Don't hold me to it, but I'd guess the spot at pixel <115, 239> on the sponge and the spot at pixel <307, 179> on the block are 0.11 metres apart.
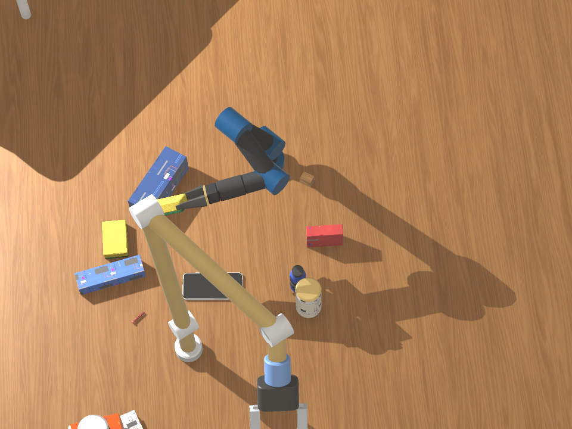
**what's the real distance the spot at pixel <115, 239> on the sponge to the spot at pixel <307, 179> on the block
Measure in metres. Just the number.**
0.54

